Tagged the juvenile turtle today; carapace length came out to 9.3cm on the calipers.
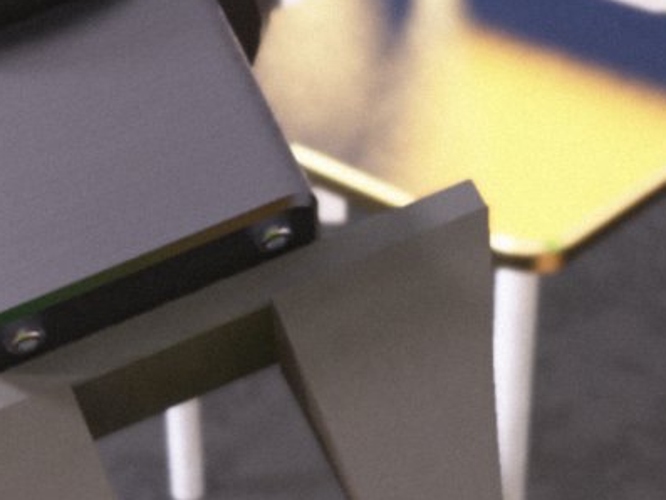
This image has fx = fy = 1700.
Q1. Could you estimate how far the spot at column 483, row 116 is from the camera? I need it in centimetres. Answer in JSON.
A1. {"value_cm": 138.9}

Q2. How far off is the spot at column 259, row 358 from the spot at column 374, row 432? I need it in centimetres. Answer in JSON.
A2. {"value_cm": 2.6}

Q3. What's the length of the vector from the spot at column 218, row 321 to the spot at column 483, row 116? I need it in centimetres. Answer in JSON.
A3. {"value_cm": 118.2}

